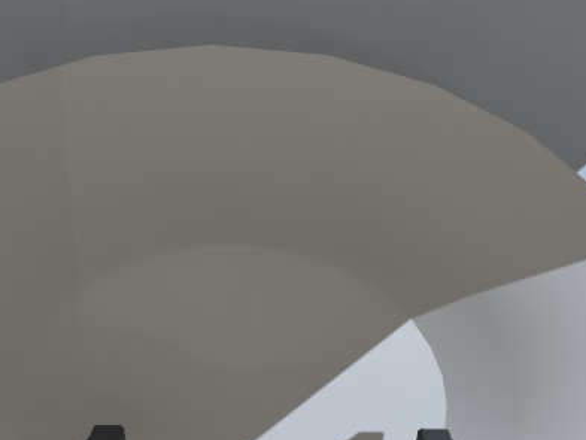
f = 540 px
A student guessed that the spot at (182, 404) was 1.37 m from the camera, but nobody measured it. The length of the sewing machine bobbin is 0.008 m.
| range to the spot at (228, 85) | 0.074 m |
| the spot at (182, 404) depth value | 0.118 m |
